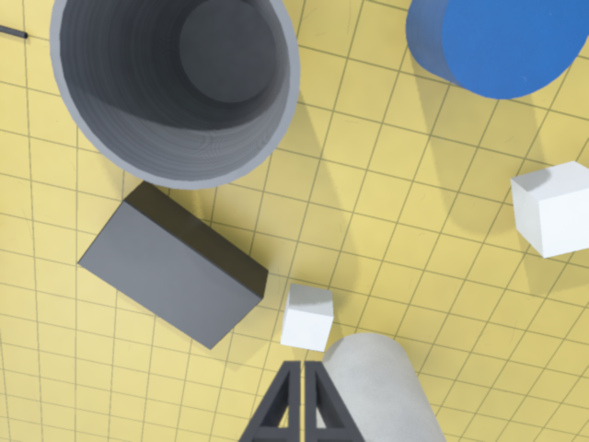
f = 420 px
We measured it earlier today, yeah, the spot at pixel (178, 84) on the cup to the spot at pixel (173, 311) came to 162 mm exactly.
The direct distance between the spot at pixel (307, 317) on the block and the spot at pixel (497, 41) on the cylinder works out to 215 mm.
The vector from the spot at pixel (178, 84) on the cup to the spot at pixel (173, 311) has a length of 162 mm.
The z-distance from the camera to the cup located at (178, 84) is 259 mm.
